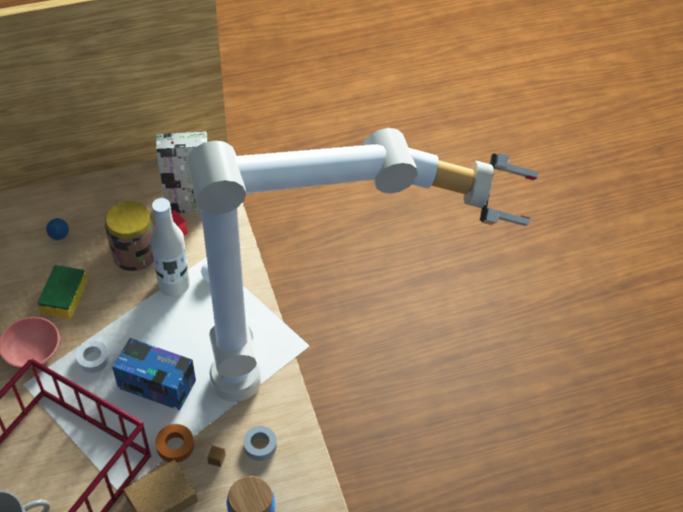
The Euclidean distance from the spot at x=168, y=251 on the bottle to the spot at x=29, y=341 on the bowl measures 1ft.
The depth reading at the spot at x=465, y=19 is 12ft.
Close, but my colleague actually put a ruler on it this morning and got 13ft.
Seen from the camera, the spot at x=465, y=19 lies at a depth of 13ft.
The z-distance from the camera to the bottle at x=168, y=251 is 7ft.
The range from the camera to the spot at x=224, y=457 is 6ft.
